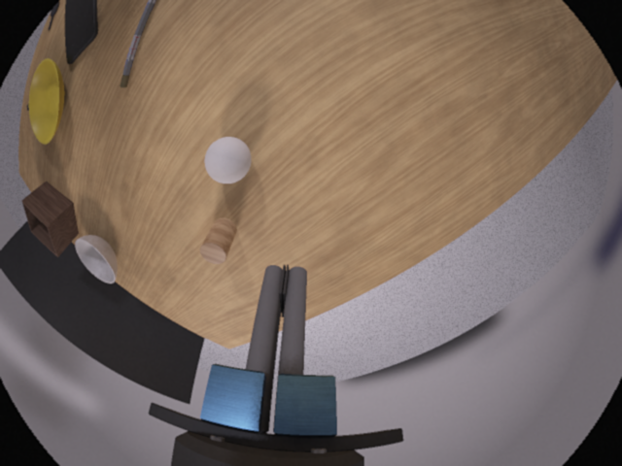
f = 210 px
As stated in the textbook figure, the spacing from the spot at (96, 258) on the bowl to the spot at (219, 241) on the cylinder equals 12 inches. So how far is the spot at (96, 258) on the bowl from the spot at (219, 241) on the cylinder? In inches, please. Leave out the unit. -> 12
